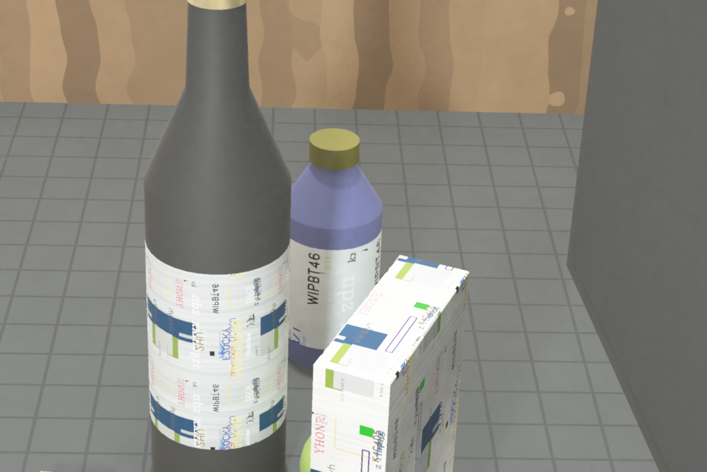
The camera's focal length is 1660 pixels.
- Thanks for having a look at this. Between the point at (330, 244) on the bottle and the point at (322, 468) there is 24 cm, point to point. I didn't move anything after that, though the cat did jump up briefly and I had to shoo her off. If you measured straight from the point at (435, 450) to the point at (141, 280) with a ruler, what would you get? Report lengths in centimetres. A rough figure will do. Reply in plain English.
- Straight line: 33 cm.
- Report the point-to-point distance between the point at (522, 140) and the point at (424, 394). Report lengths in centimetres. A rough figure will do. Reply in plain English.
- 52 cm
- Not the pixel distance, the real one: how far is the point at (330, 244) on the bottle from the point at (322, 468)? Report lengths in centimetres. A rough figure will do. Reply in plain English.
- 24 cm
